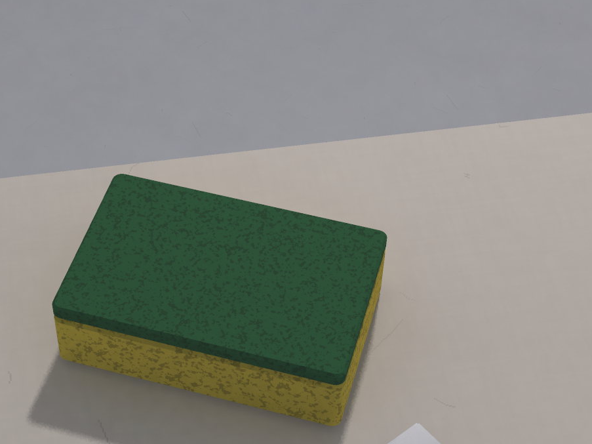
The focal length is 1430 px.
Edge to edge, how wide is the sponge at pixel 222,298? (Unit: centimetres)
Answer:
7.3 centimetres.
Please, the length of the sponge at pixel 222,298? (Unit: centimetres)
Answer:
10.7 centimetres.
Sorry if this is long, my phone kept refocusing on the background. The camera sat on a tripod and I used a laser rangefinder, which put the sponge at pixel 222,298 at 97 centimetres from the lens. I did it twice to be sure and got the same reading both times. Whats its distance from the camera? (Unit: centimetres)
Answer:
97 centimetres.
